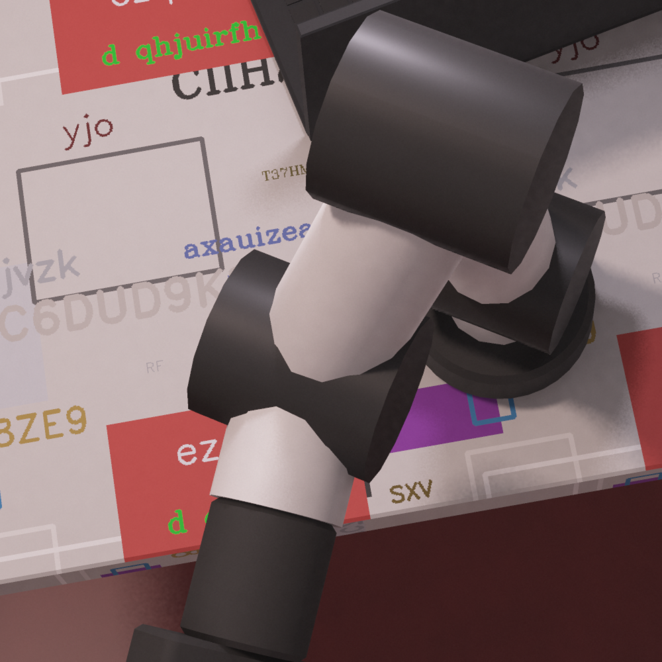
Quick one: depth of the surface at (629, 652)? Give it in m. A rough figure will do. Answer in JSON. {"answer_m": 1.9}
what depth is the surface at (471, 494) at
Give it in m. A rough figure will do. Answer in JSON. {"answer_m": 1.2}
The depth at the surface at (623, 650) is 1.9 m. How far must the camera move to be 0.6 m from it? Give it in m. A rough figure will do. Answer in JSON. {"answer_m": 1.3}
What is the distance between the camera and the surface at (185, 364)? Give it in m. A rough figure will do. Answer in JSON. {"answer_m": 1.2}
